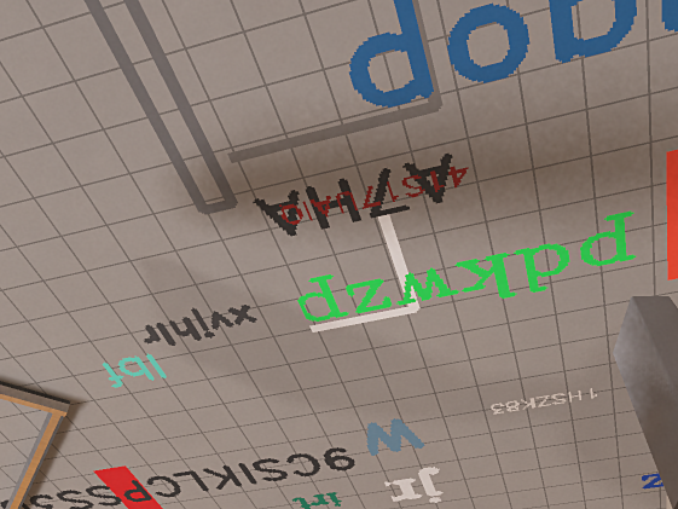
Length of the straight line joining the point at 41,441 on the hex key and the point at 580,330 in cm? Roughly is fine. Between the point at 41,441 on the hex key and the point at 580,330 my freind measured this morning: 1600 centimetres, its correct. I think there's been a mix-up: it looks like 13 centimetres, not 1600 centimetres.
